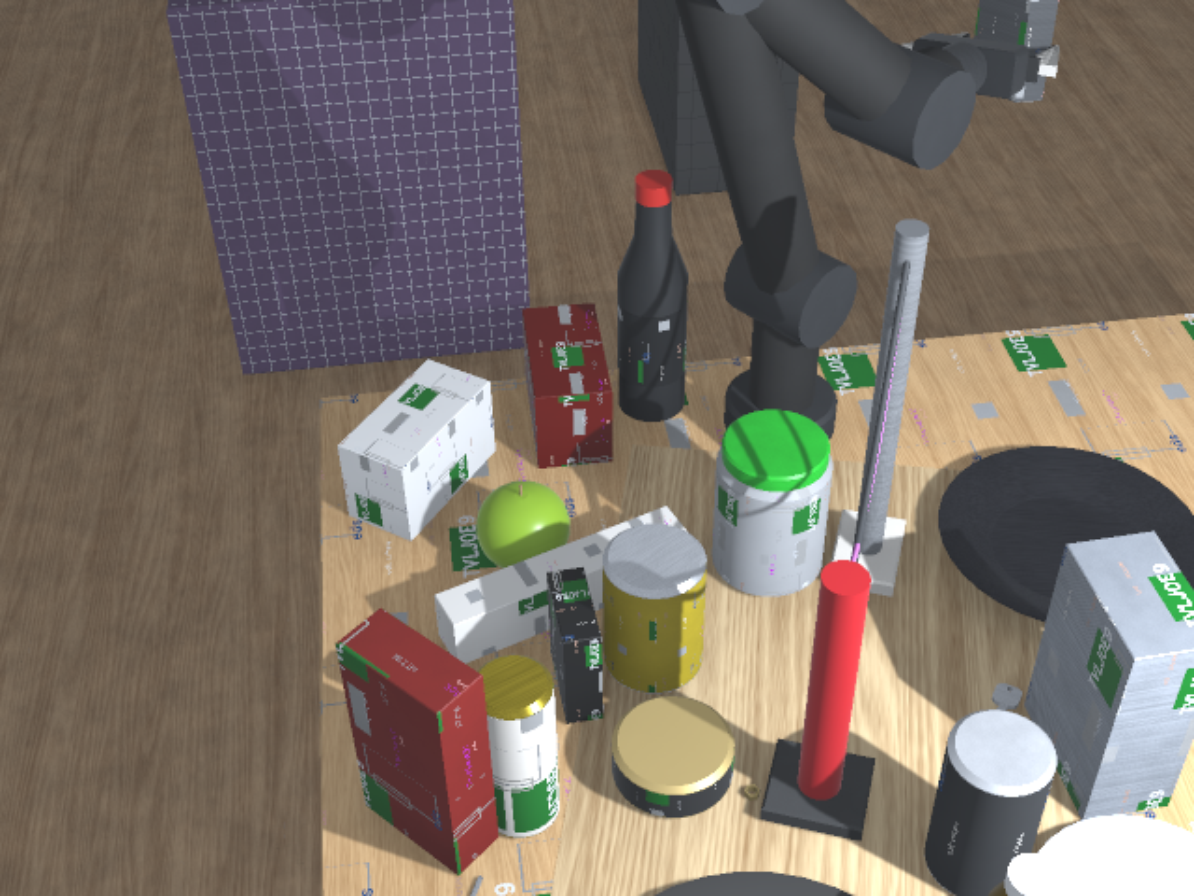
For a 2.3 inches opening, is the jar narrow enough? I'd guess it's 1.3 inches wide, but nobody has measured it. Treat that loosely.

No

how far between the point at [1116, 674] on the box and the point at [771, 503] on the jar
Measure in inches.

~11 inches

